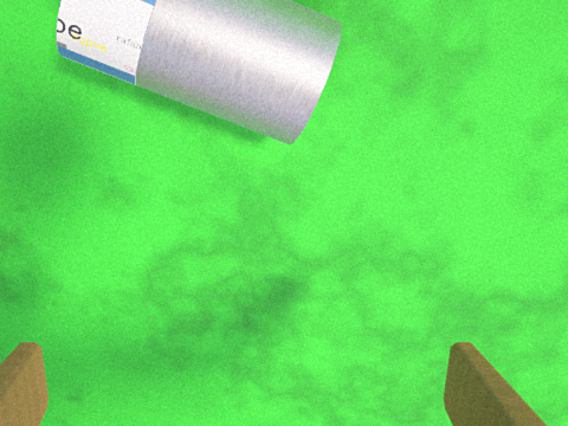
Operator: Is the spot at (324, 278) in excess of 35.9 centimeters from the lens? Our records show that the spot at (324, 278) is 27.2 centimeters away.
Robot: nope
